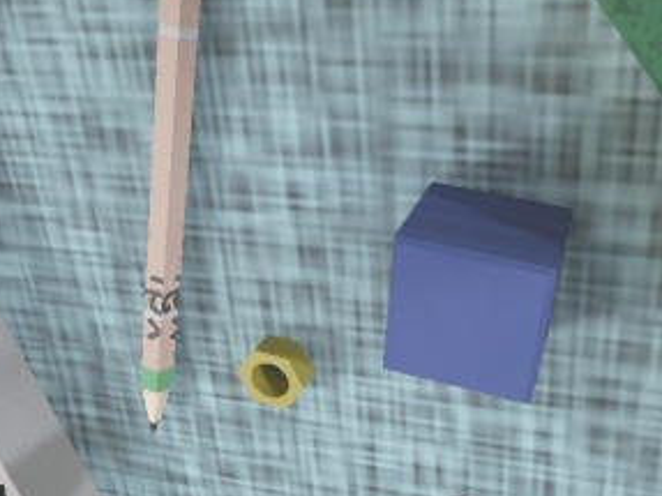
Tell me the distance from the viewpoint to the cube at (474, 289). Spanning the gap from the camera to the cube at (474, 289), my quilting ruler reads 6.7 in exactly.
6.7 in
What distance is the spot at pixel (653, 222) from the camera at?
Around 7.3 in
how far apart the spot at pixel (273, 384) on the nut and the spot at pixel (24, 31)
Around 4.5 in
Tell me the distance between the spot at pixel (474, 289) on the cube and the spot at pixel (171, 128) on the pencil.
Around 3.4 in
